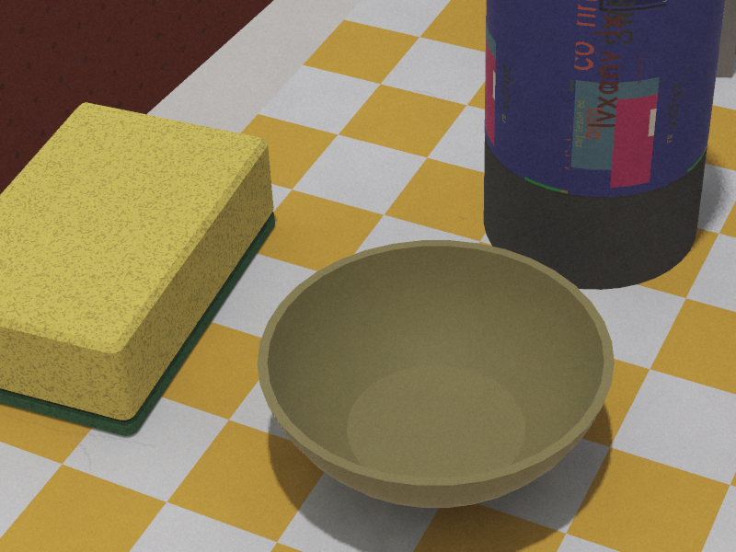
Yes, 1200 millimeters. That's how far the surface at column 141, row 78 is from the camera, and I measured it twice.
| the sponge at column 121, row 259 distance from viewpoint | 525 millimeters |
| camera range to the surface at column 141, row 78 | 1200 millimeters |
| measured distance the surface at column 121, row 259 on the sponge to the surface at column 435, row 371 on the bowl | 107 millimeters |
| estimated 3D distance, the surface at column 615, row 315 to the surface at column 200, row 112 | 198 millimeters |
